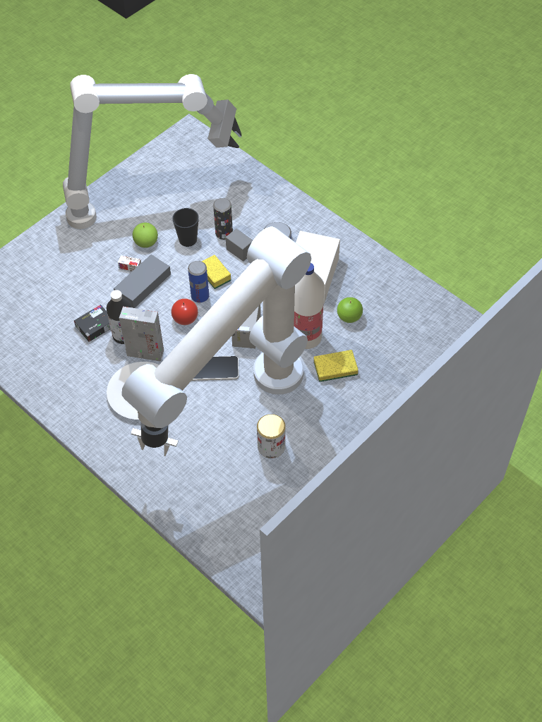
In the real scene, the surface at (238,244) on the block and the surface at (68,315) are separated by 0.53 metres, point to point.
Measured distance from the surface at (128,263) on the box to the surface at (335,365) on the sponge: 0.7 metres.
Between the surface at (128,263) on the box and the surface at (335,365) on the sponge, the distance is 0.7 metres.
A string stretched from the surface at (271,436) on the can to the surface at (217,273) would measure 0.62 metres.
